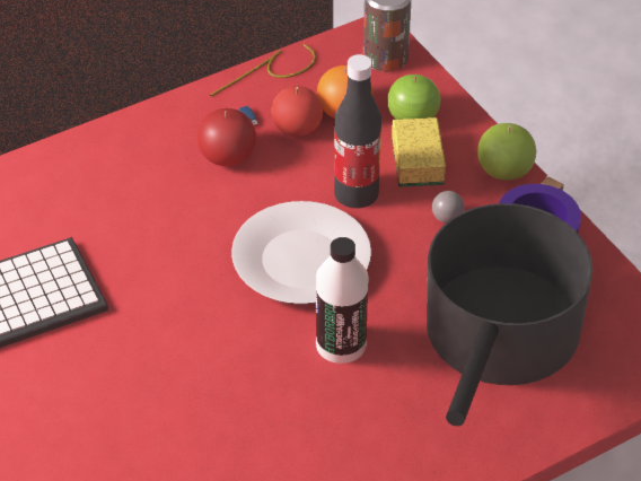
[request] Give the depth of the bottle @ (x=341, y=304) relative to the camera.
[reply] 2.23 m
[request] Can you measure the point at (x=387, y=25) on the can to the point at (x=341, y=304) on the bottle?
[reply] 0.54 m
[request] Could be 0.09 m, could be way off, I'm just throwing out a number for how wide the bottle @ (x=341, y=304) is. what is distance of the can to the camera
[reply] 2.63 m
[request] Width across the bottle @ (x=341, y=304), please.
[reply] 0.06 m
